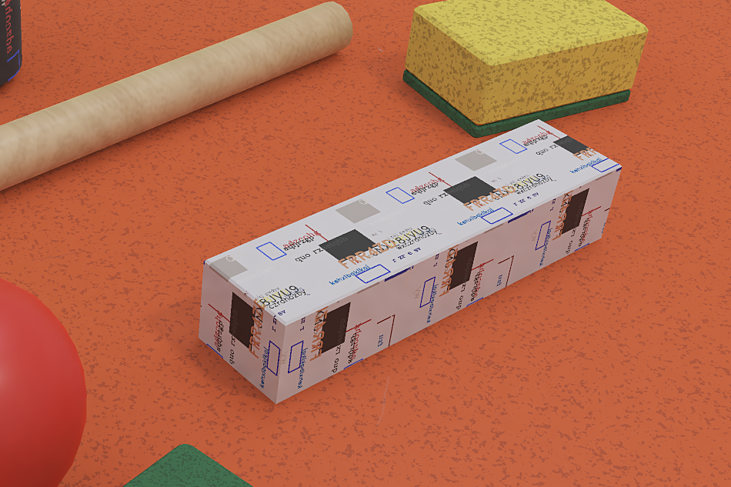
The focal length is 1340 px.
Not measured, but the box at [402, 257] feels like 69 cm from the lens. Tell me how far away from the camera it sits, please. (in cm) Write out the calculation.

Physical span ≈ 5.5 cm
Edges: (378, 187), (443, 318)
Apparent span = √((443 − 378)² + (318 − 187)²) = 146 px
Depth = focal length × physical span ÷ apparent span = 1340 × 5.5 ÷ 146 = 50.5 cm
